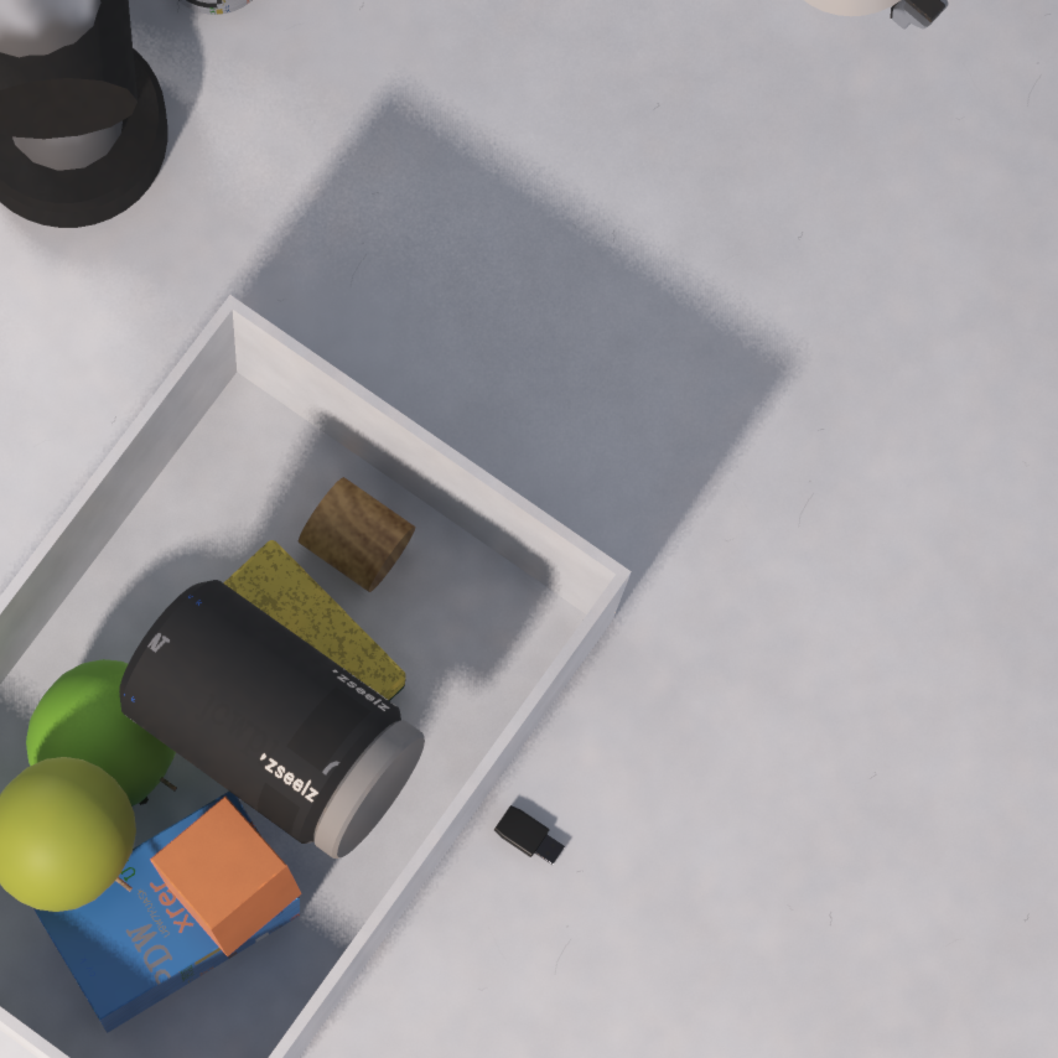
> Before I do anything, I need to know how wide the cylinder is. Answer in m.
About 0.05 m.
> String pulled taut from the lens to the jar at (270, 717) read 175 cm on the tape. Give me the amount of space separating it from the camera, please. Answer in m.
1.75 m.
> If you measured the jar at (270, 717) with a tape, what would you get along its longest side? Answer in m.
About 0.15 m.
